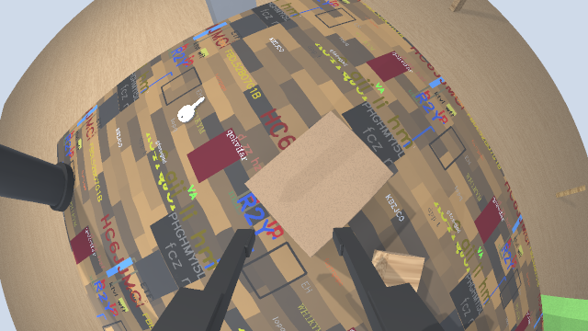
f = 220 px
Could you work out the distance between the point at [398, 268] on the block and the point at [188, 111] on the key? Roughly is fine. 12 inches
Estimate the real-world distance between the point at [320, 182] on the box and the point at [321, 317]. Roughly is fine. 6 inches
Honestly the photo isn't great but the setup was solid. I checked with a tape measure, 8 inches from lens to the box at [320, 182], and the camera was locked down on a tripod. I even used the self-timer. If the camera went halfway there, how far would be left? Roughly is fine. 4 inches
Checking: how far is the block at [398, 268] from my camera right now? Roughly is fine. 8 inches
